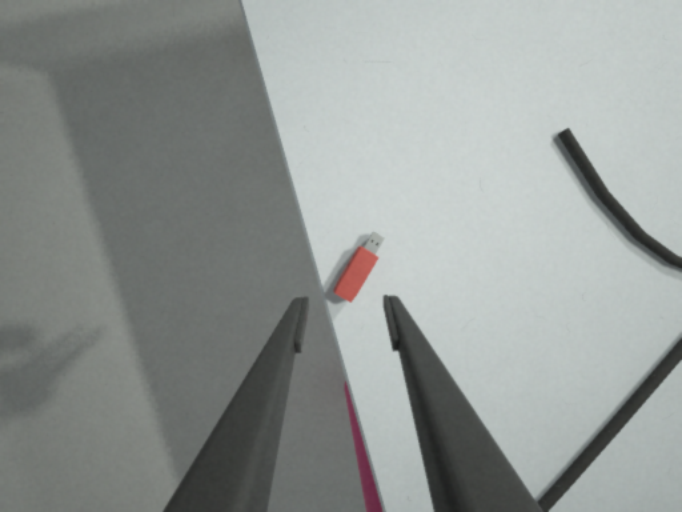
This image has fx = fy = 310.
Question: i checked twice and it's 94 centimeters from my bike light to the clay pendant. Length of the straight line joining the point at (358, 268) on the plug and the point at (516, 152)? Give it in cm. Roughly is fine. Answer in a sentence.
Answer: A string stretched from the point at (358, 268) on the plug to the point at (516, 152) would measure 13 centimeters.

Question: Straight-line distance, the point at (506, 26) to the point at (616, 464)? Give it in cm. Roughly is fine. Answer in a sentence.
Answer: The point at (506, 26) and the point at (616, 464) are 31 centimeters apart.

